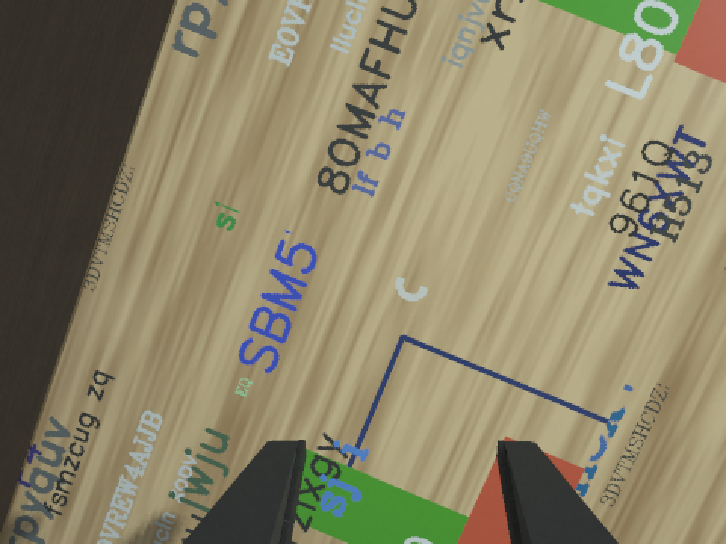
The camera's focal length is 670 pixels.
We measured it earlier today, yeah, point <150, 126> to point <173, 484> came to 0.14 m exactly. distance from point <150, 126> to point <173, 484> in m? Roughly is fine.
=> The answer is 0.14 m.
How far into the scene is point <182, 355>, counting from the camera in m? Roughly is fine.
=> The camera is 0.27 m from point <182, 355>.
